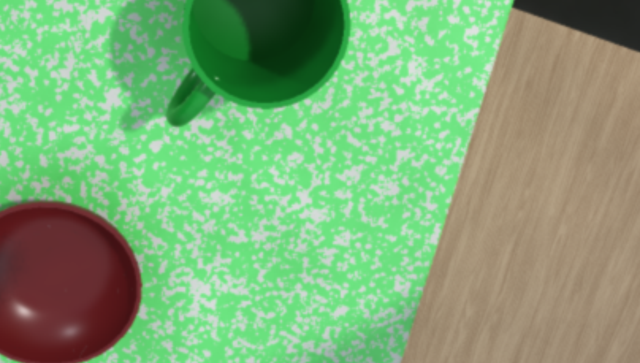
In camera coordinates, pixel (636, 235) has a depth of 1.34 metres.
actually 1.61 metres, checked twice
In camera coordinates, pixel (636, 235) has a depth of 1.61 metres.
